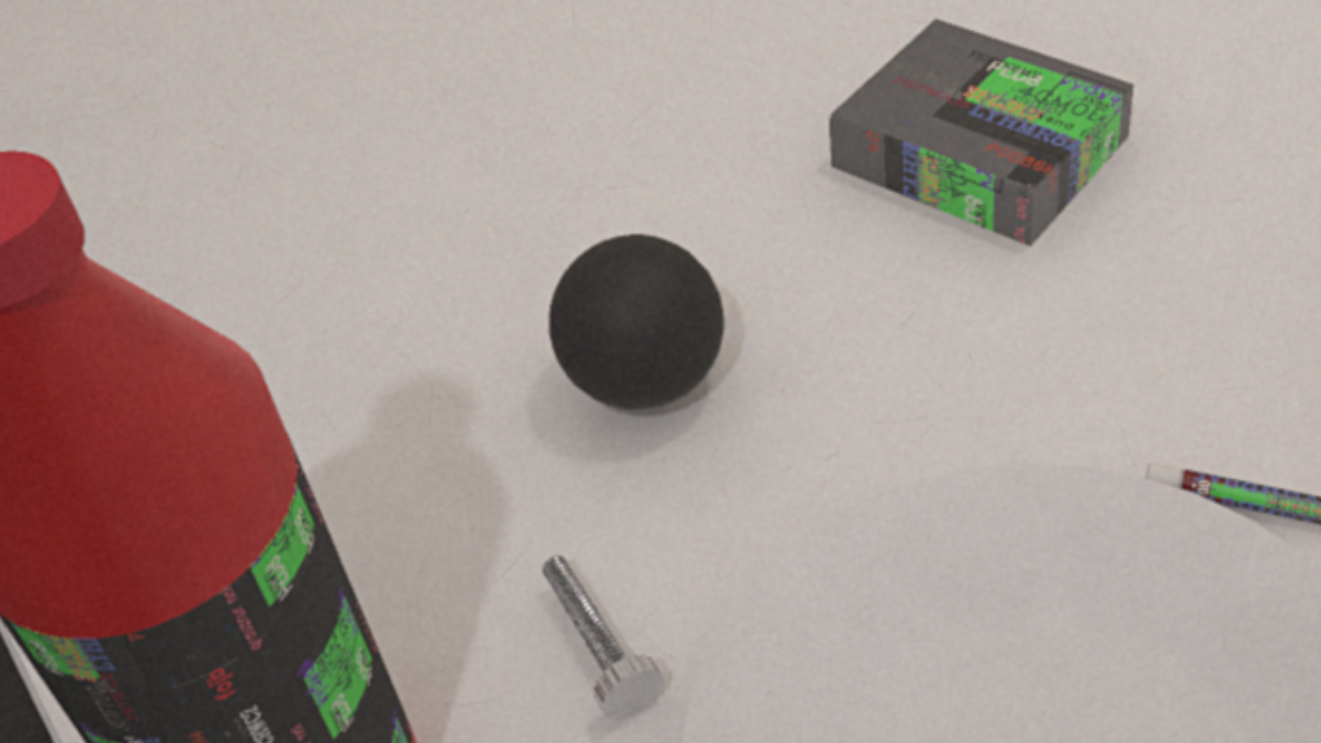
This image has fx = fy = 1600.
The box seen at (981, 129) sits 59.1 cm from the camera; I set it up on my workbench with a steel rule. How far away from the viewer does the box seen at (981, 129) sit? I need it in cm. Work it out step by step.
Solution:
Distance from the camera = 59.1 cm, as given
So the depth is 59.1 cm.
